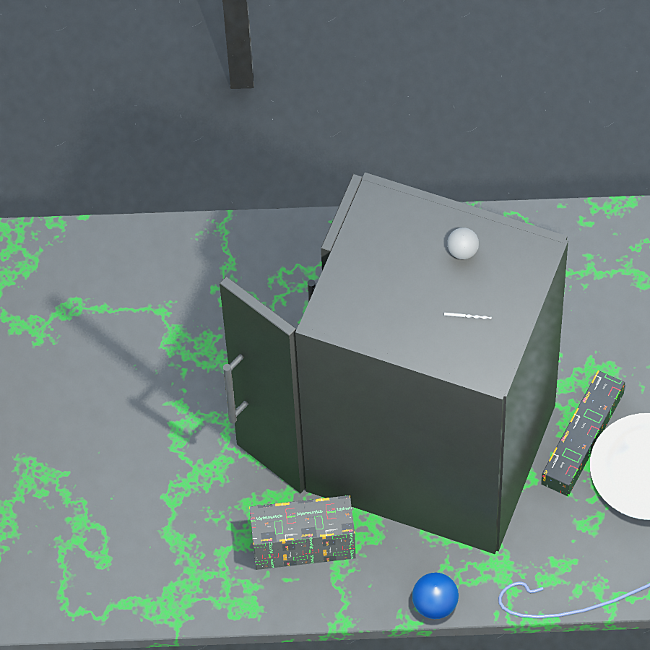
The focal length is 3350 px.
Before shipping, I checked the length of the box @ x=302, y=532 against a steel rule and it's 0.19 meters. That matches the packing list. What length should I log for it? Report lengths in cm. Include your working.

True size = 19.0 cm (your figure)
No estimate is needed, so the answer is 19.0 cm.
